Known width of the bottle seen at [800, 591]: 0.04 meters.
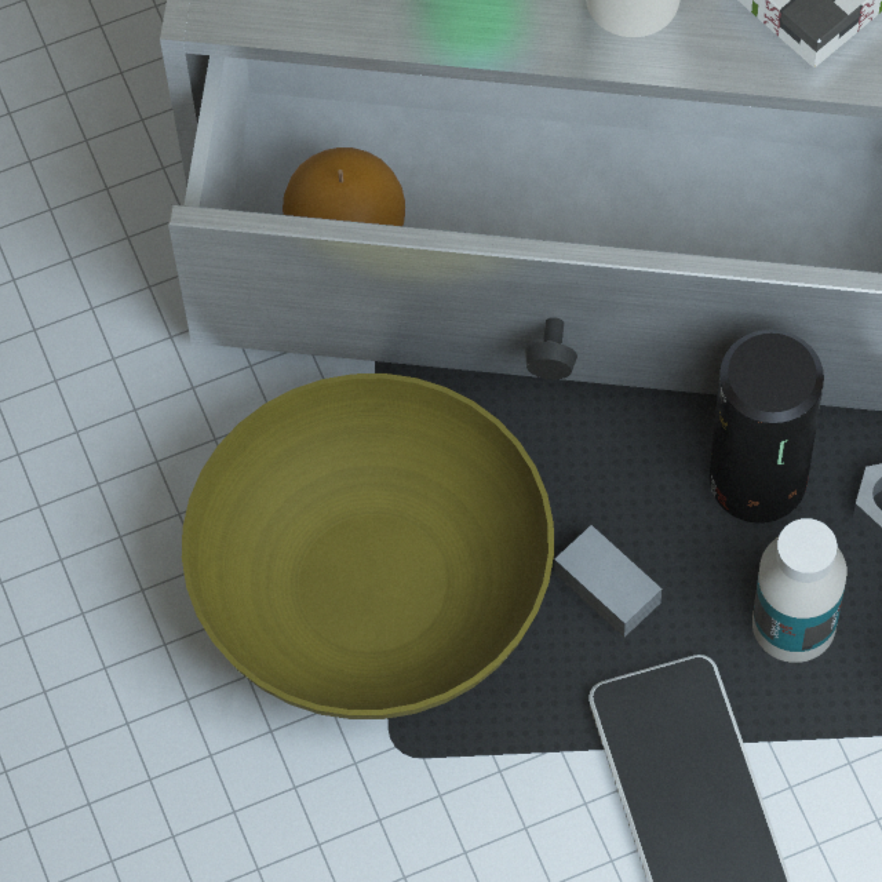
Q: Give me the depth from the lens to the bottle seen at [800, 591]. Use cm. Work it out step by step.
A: Physical span = 4.0 cm (your figure)
Edge pixels: (757, 583), (841, 597)
Span in pixels = √((841 - 757)² + (597 - 583)²) = 85 px
Focal length ≈ 3600 px
Depth = focal length × physical span / span in pixels = 3600 × 4.0 / 85 = 169.4 cm
